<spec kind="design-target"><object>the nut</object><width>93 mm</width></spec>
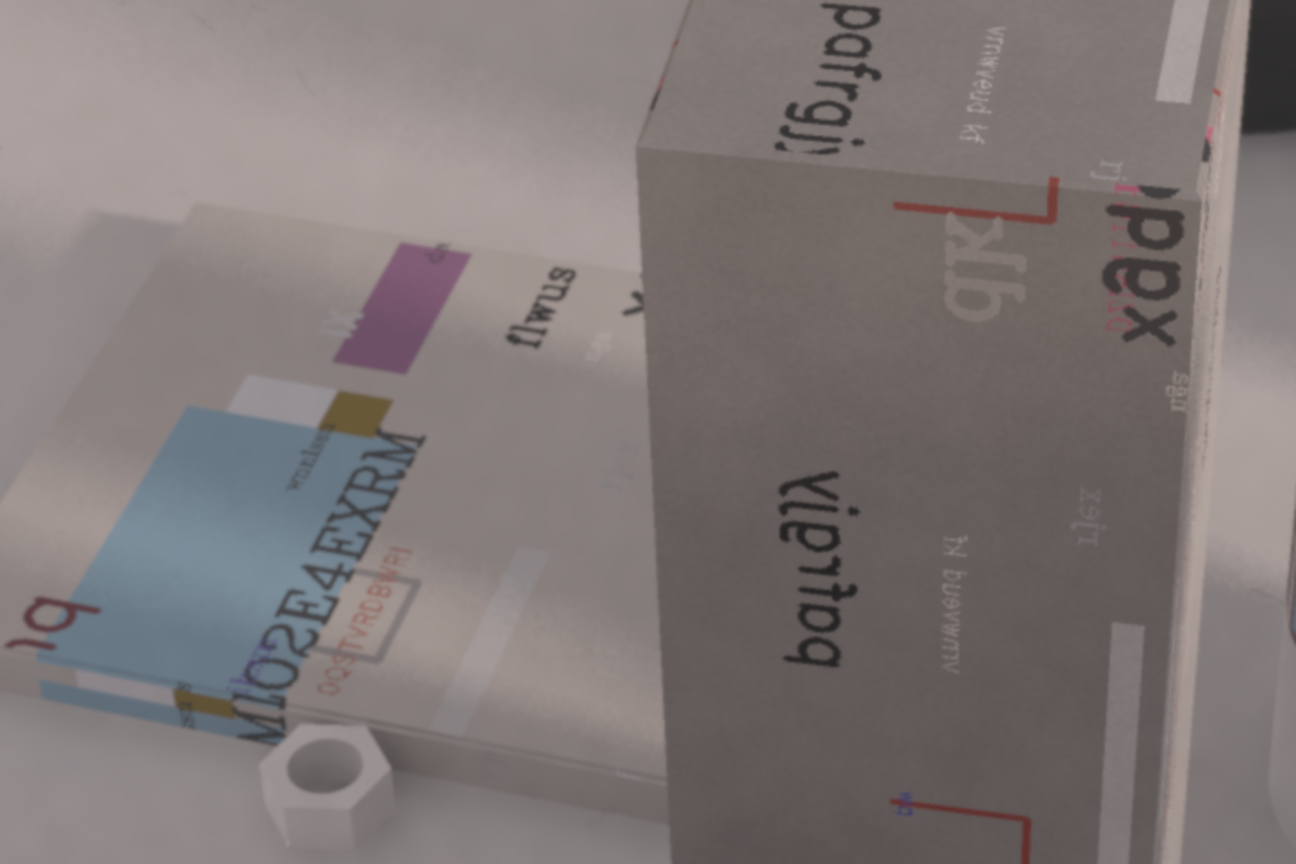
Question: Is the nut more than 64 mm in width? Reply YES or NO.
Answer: NO.

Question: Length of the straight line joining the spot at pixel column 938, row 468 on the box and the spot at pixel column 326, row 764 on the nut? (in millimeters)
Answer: Approx. 209 mm.

